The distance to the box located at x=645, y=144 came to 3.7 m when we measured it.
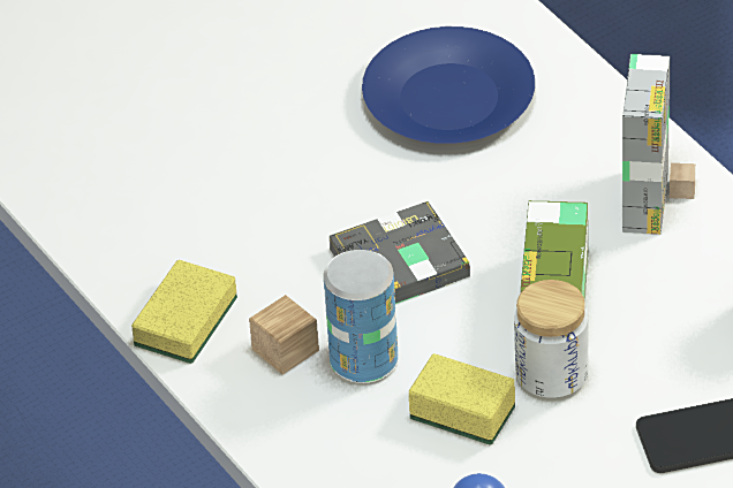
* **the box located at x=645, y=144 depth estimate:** 3.7 m.
